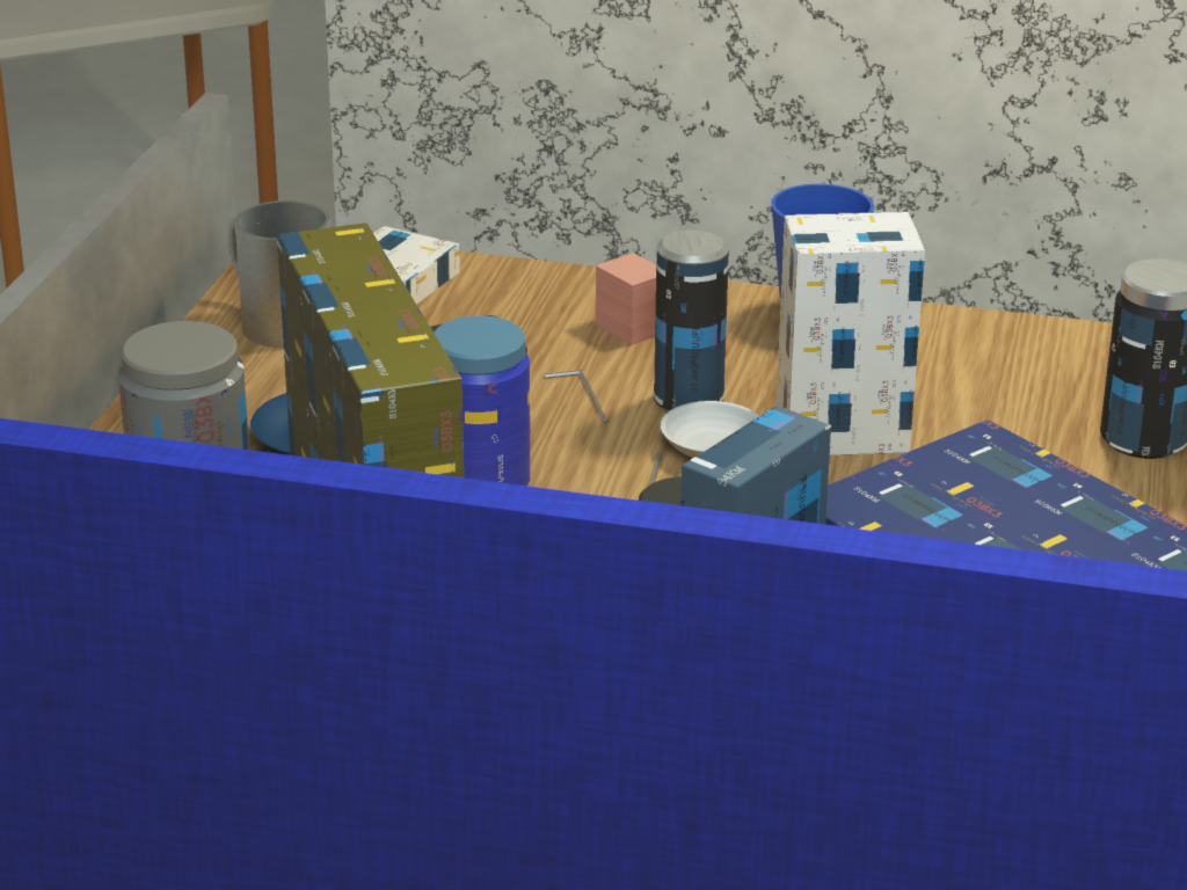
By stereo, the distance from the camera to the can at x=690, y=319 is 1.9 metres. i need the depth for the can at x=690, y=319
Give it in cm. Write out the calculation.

Distance from the camera = 190.0 cm (given)
Answer: 190.0 cm
